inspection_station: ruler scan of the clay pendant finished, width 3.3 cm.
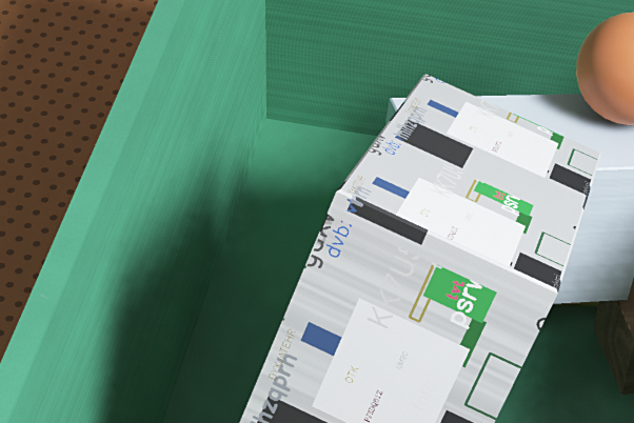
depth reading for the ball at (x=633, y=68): 63 cm
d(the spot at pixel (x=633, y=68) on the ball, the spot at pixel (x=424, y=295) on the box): 19.2 cm
